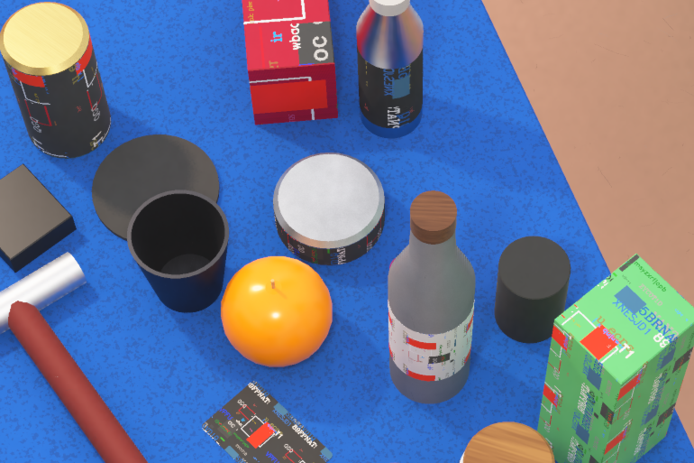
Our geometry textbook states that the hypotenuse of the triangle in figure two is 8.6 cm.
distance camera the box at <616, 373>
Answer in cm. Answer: 117.6 cm
